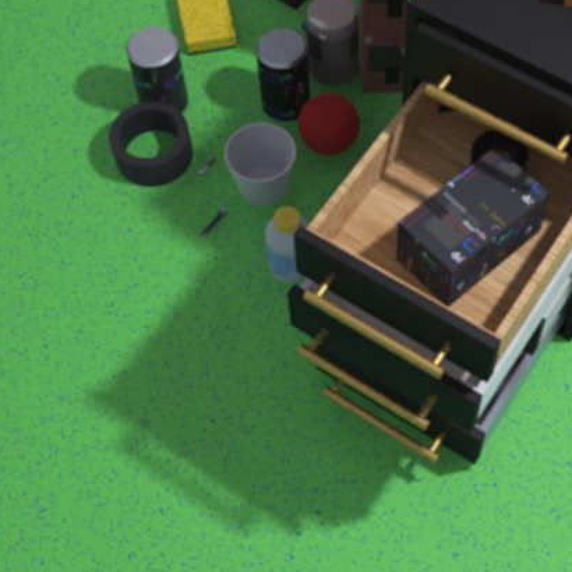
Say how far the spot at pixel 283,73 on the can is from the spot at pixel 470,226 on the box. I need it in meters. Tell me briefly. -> Estimated: 0.486 m.
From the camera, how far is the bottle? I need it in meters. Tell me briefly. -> Around 1.424 m.
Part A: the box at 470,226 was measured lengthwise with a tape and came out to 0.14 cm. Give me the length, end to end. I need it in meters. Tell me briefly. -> I think there's been a mix-up: it looks like 0.145 m, not 0.14 cm.
